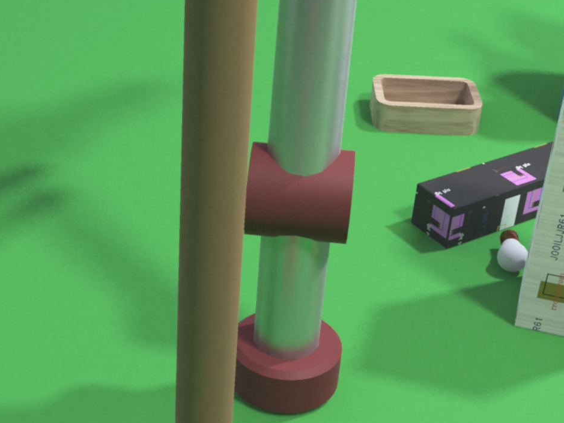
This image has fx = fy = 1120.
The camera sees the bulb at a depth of 84.1 centimetres.
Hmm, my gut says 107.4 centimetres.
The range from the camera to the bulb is 84.1 centimetres.
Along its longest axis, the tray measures 10 centimetres.
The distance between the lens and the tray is 102.6 centimetres.
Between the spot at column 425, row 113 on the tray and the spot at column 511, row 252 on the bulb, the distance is 22.4 centimetres.
